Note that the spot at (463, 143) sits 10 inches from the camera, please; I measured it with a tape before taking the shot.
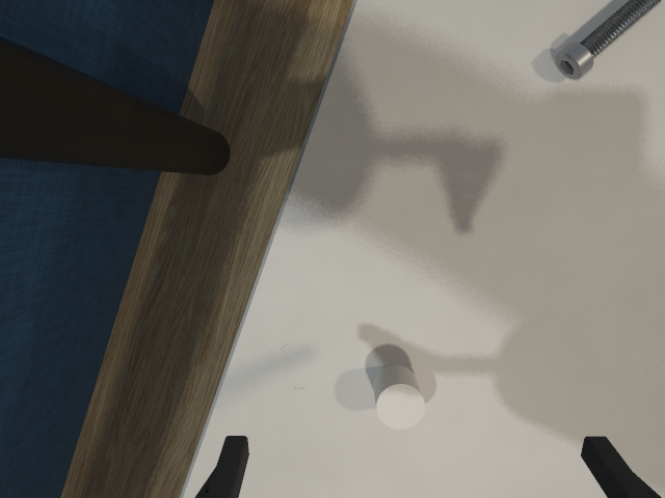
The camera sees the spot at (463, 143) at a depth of 10 inches.
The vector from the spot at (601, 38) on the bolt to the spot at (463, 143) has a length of 3 inches.
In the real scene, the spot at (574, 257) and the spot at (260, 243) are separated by 33 inches, point to point.
